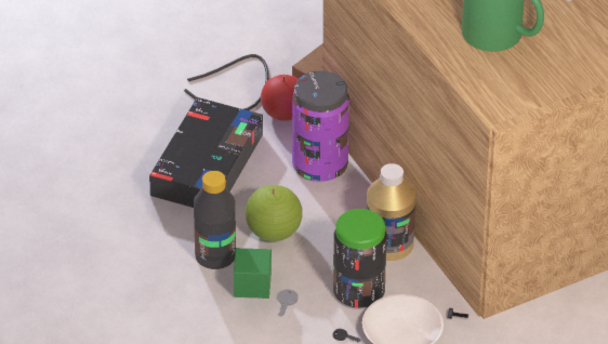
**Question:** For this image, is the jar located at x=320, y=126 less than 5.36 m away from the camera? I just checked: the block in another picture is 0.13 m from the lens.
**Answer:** Yes

